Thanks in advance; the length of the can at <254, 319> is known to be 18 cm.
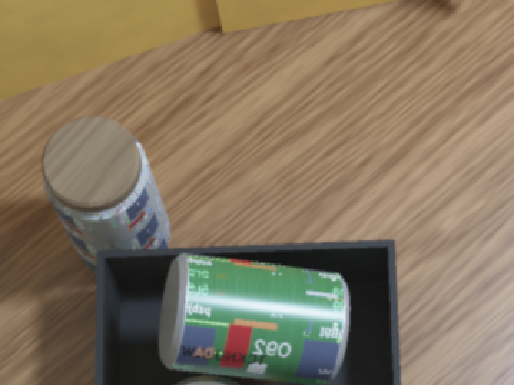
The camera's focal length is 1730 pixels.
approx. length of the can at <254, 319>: 18 cm
